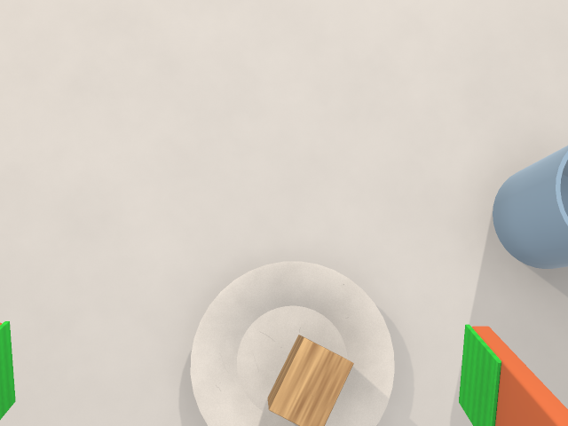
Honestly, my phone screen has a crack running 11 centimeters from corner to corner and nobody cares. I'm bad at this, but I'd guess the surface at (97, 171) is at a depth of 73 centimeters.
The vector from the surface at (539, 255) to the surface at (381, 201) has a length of 12 centimeters.
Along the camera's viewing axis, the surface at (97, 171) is 45 centimeters out.
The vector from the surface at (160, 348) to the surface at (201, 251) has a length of 8 centimeters.
